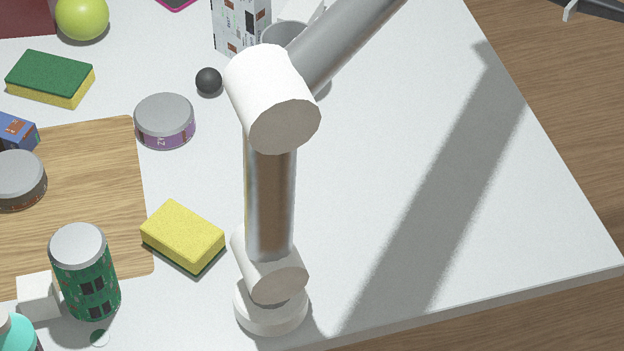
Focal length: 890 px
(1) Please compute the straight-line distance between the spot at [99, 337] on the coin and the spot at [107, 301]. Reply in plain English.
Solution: Straight-line distance, the spot at [99, 337] on the coin to the spot at [107, 301]: 1.8in.
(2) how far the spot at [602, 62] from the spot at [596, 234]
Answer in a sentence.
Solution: Going straight from the spot at [602, 62] to the spot at [596, 234] covers 56.4in.
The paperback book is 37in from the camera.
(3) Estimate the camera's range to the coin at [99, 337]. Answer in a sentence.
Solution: Measured from the camera, the coin at [99, 337] is 41.3in away.
